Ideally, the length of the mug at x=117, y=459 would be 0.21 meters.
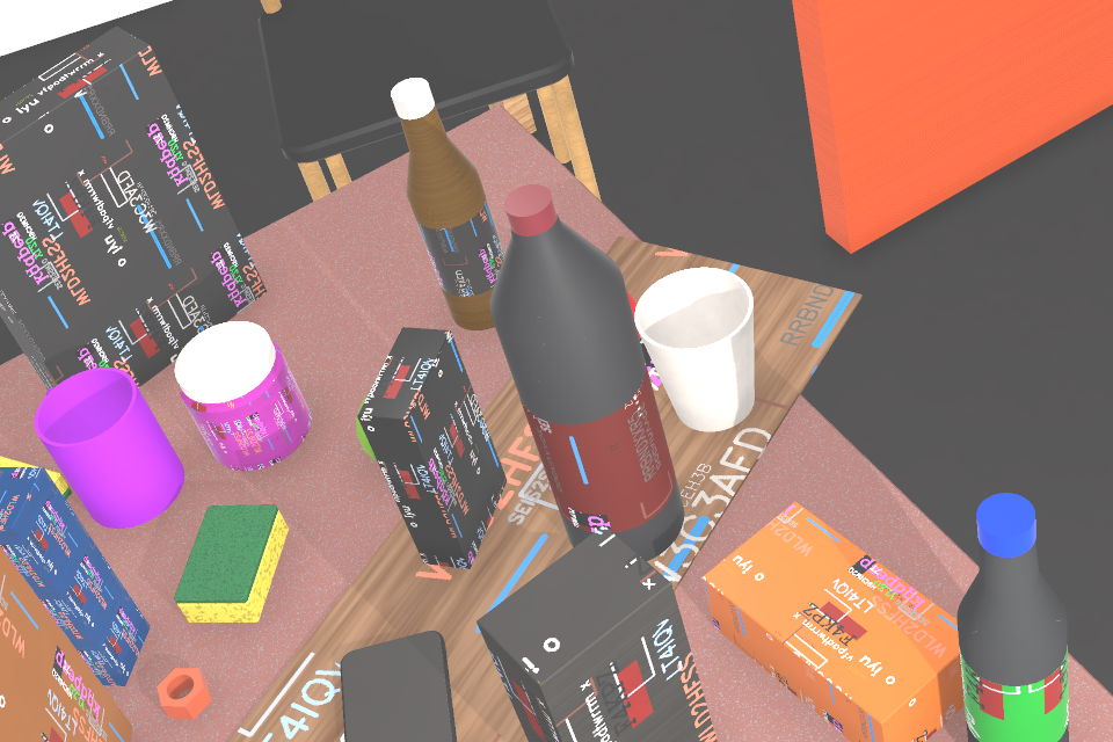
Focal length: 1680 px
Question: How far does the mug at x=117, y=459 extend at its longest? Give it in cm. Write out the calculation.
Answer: Distance from the camera ≈ 134.0 cm
Edge pixels: (69, 378), (150, 519)
Span in pixels = √((150 - 69)² + (519 - 378)²) = 163 px
Physical span = distance from the camera × span in pixels / focal length = 134.0 × 163 / 1680 = 13.0 cm
